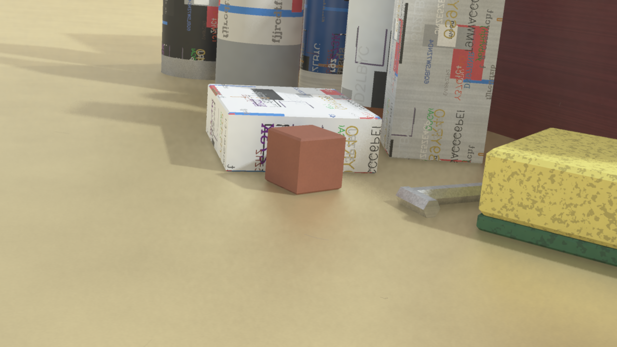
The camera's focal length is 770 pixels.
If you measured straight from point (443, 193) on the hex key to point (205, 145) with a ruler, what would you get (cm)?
approximately 13.5 cm
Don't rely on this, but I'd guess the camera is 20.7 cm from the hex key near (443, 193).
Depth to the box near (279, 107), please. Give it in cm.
approximately 36.6 cm
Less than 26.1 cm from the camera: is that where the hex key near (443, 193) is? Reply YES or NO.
NO
